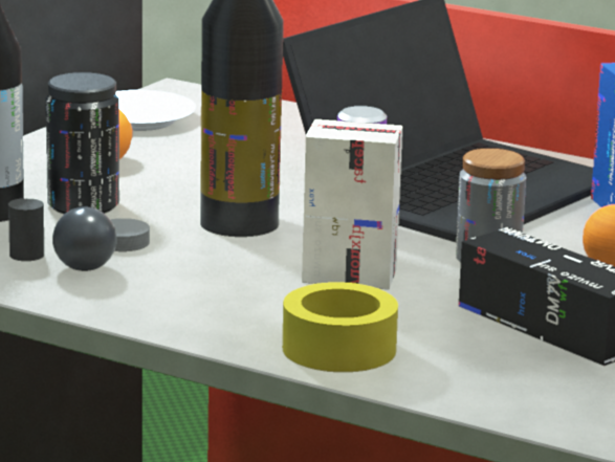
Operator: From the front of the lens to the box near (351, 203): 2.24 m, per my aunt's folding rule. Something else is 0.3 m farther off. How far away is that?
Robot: 2.54 m
